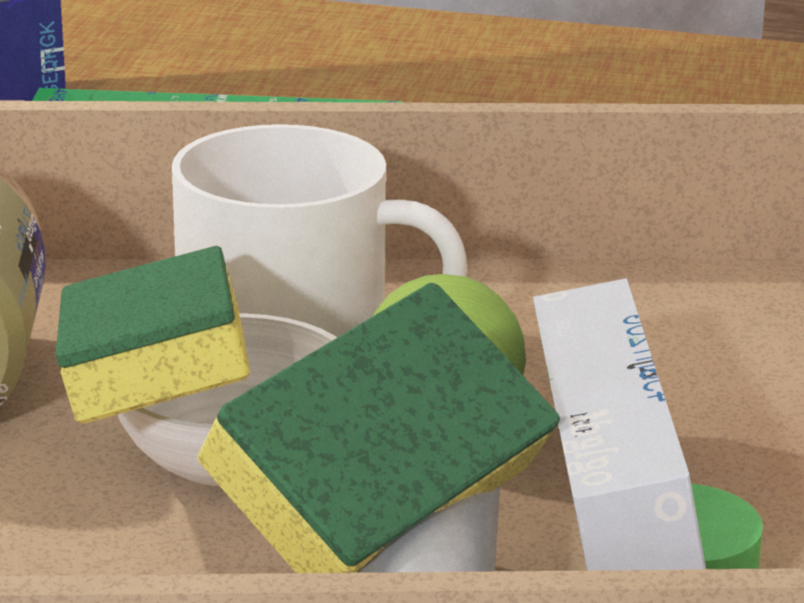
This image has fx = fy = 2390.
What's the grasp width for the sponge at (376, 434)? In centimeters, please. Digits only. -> 6.9
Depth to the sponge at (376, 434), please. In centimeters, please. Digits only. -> 77.9
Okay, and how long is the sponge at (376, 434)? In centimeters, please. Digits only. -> 10.7
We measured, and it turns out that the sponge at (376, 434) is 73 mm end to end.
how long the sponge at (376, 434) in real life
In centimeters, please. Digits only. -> 7.3
